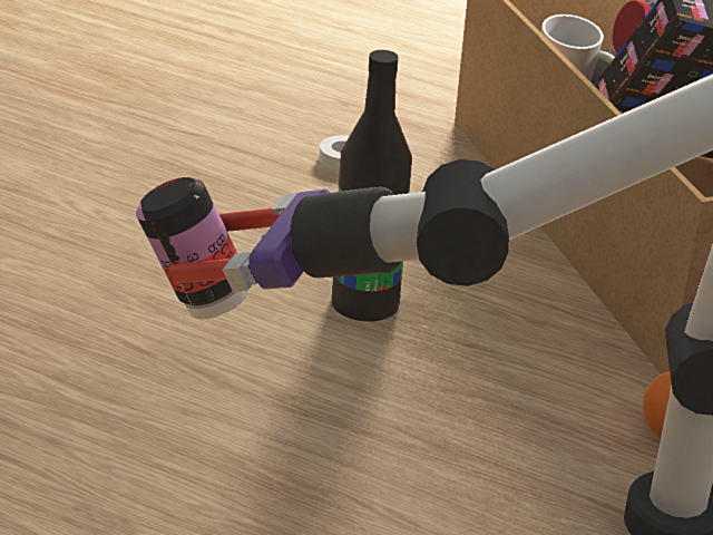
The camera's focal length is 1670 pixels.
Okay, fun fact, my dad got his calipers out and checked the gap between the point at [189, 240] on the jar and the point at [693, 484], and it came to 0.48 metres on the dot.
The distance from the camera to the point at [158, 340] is 1.69 metres.
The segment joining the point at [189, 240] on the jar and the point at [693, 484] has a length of 0.48 metres.
